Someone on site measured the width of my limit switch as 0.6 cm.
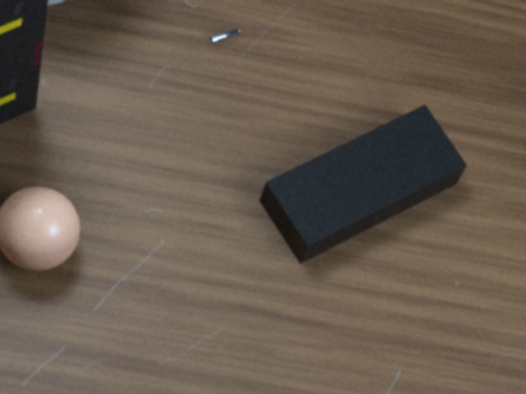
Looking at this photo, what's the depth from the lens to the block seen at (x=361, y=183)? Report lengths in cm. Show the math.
Physical size ~ 4.7 cm
Opposite edges: (343, 144), (382, 221)
Size in pixels = sqrt((382 - 343)**2 + (221 - 144)**2) = 86 px
Focal length ~ 1870 px
Depth = focal length * physical size / size in pixels = 1870 * 4.7 / 86 = 102.2 cm
